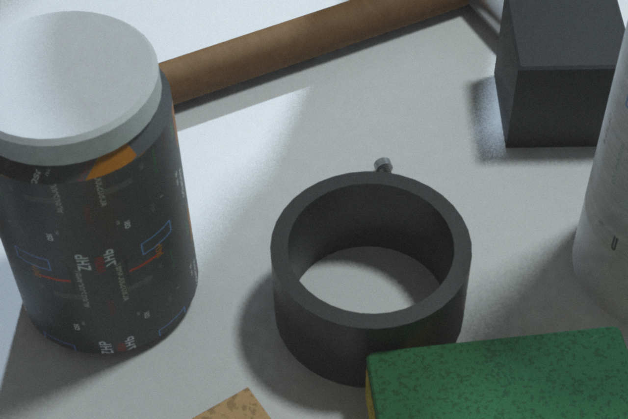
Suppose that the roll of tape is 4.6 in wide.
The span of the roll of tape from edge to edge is 4.6 in.
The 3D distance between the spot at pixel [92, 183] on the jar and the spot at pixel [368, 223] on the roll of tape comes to 8.6 in.
